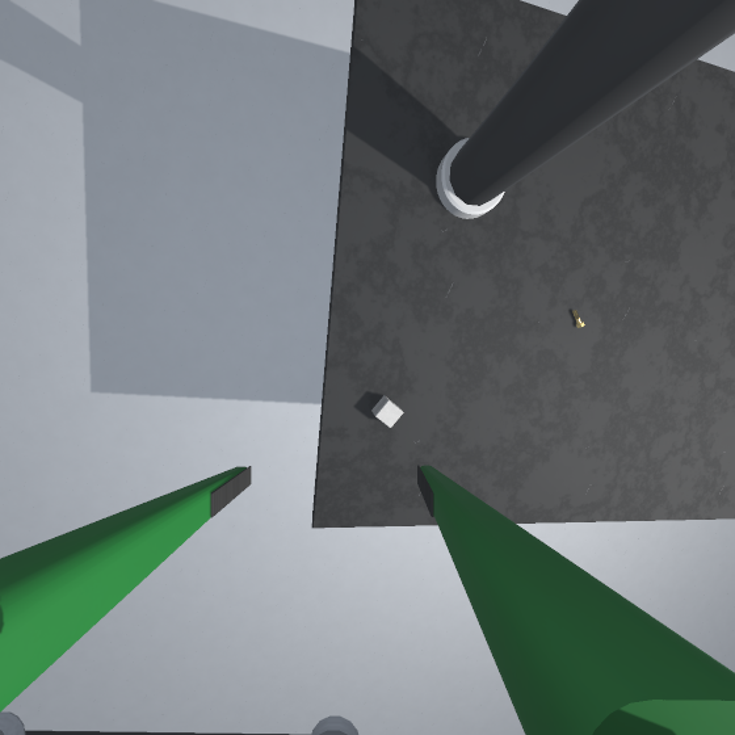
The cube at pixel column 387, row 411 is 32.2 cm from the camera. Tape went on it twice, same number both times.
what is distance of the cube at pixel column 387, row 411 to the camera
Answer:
32.2 cm
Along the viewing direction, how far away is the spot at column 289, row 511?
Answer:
about 101.3 cm
